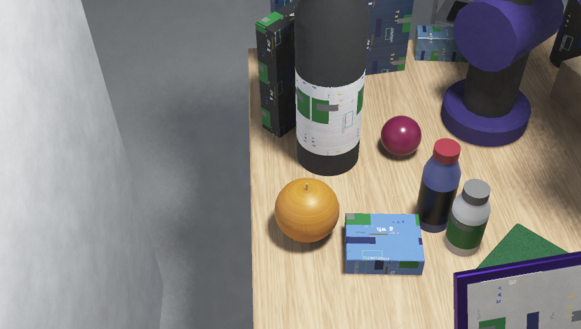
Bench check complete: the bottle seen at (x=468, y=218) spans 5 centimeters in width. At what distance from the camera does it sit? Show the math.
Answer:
True size ≈ 5.0 cm (from the question)
Edge pixels: (451, 213), (486, 222)
Size in pixels = √((486 - 451)² + (222 - 213)²) = 36 px
Focal length ≈ 630 px
Distance from the camera = focal length × true size / size in pixels = 630 × 5.0 / 36 = 87.5 cm
